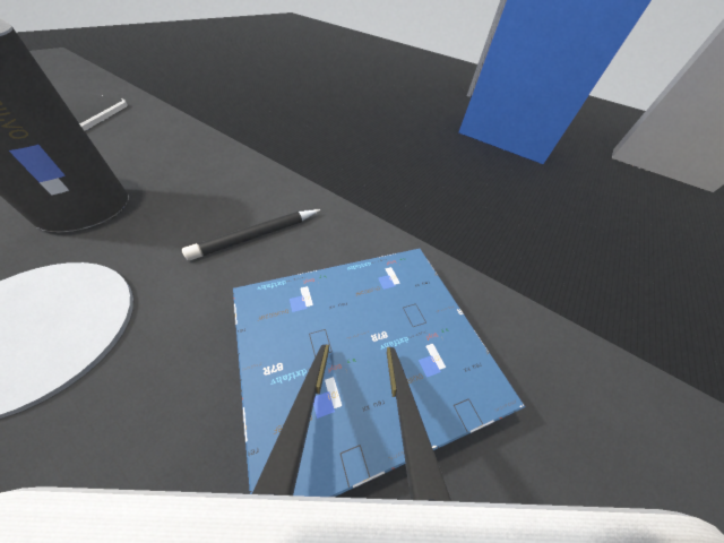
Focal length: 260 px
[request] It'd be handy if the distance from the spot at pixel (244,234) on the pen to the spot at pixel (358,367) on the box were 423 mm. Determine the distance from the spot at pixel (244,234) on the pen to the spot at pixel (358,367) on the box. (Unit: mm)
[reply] 145 mm
